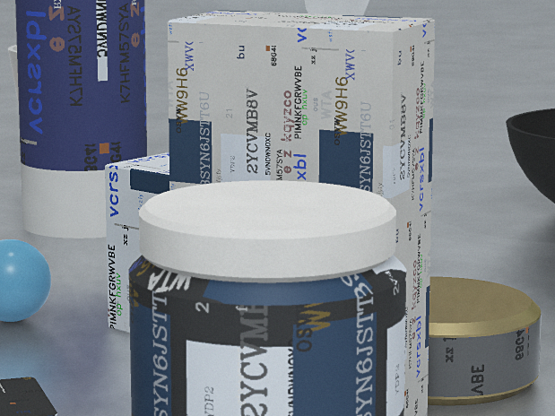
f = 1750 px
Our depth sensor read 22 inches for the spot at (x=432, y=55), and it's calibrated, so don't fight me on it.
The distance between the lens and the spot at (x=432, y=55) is 22 inches.
